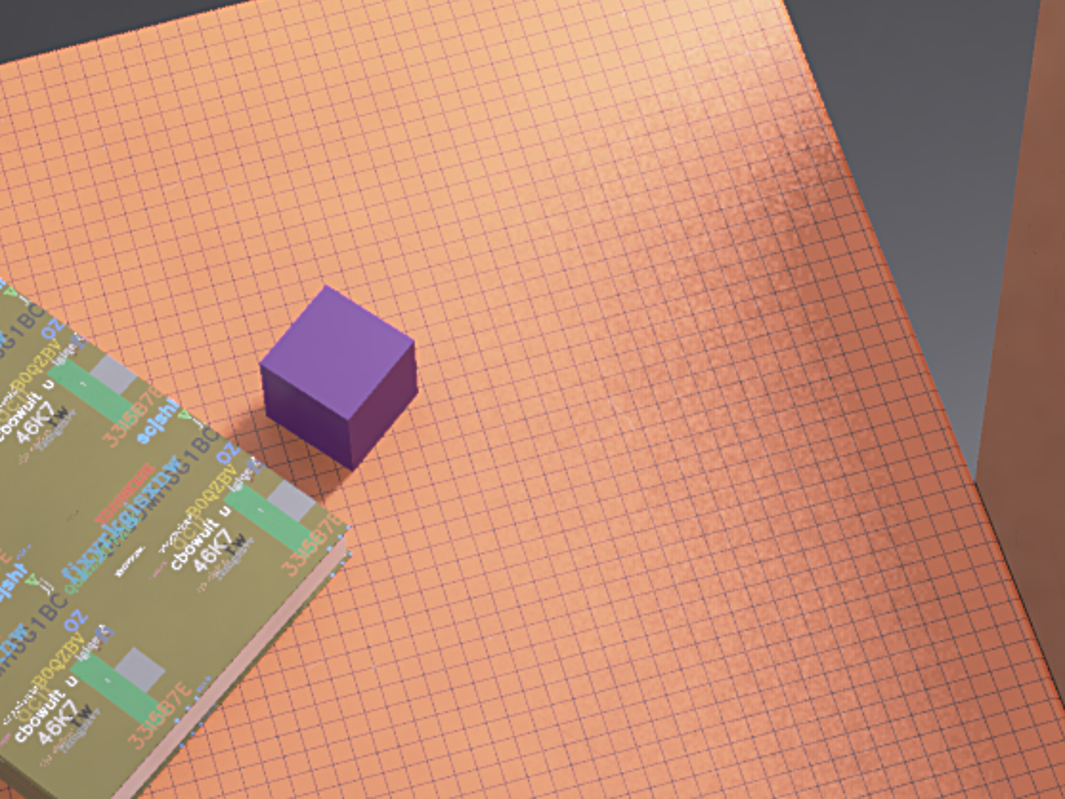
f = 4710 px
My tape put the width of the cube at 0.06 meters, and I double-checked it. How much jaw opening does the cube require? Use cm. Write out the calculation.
Actual size = 6.0 cm (from the question)
No estimate is needed, so the answer is 6.0 cm.
